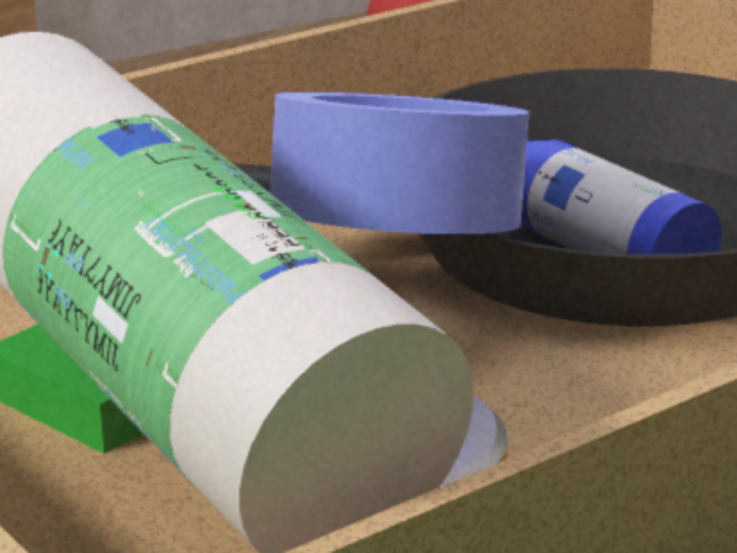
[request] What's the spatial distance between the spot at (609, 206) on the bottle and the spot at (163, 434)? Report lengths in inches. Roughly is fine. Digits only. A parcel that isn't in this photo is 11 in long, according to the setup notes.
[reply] 13
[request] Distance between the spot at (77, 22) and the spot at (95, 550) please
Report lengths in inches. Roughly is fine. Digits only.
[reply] 134
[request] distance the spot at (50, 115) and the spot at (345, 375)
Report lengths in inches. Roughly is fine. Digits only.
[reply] 7
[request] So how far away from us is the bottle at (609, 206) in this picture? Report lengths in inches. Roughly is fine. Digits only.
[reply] 33
